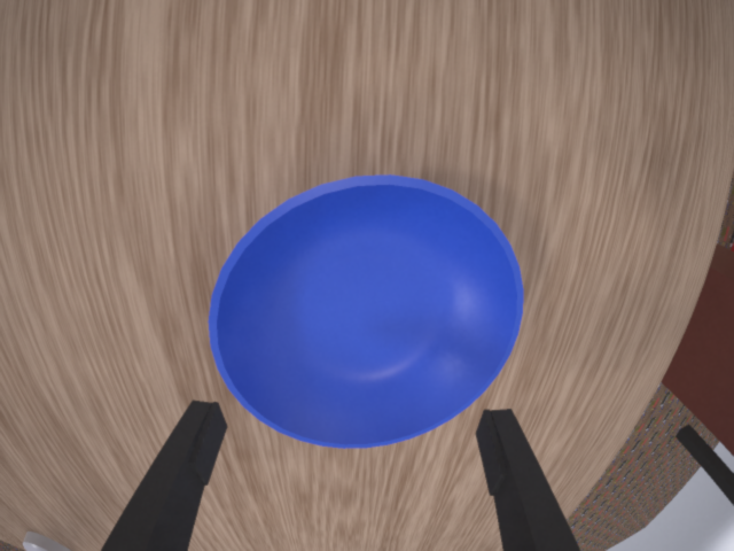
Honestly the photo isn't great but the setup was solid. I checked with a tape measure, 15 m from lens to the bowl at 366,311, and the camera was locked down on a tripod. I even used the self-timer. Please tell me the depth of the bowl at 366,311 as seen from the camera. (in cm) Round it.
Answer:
About 15 centimeters, going by the photo. Is 15 m a typo?
